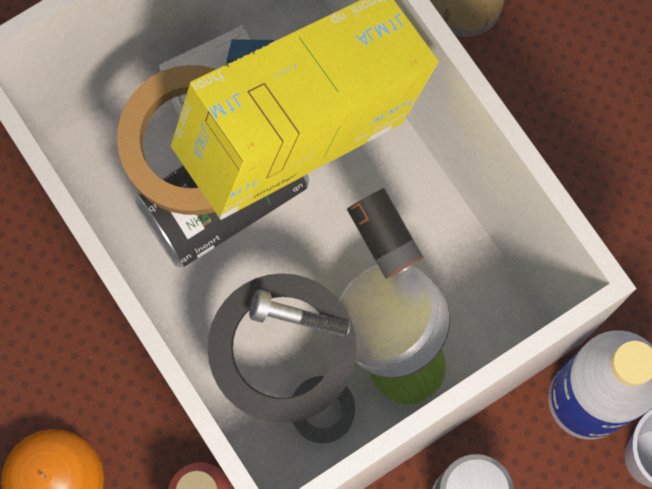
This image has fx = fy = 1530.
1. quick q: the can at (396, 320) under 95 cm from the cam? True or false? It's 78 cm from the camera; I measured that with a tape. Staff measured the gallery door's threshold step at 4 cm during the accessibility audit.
true
